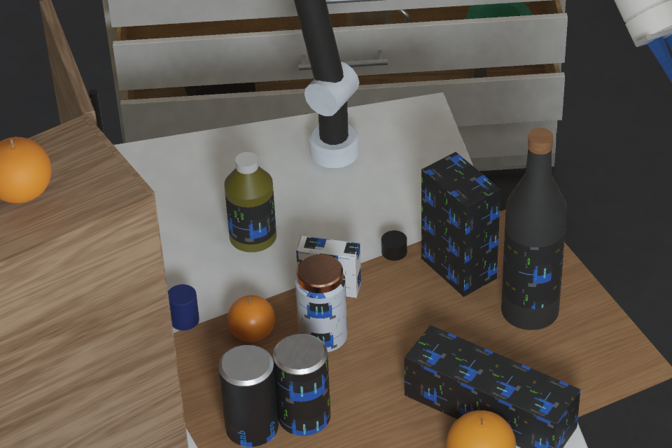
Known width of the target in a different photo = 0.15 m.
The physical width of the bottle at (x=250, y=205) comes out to 0.06 m.
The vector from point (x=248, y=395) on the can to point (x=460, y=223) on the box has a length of 0.37 m.
